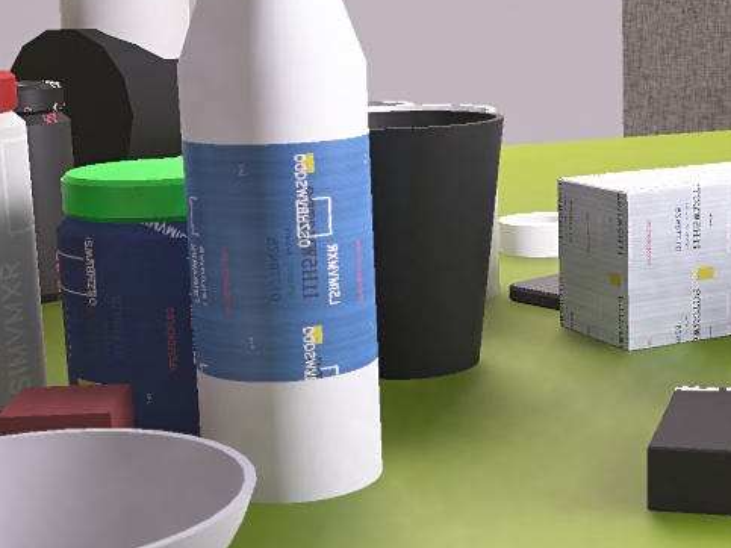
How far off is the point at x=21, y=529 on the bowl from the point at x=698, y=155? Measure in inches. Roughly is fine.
41 inches
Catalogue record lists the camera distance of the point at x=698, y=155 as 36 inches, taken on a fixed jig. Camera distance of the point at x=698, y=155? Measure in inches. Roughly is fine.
36 inches
